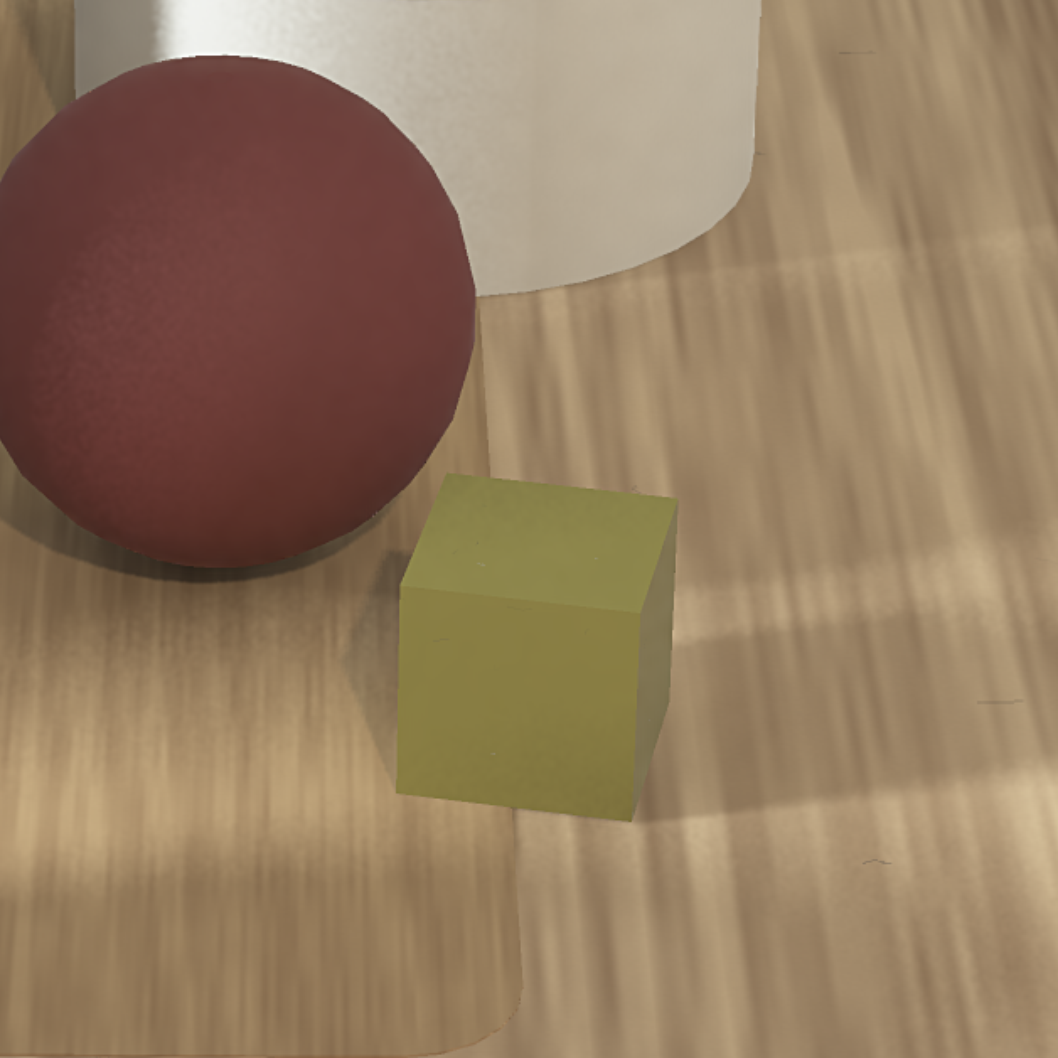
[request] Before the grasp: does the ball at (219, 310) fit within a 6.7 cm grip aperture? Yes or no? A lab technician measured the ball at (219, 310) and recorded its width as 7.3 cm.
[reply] No
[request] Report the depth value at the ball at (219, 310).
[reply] Roughly 78.4 cm
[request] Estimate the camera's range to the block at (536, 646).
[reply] Roughly 75.9 cm
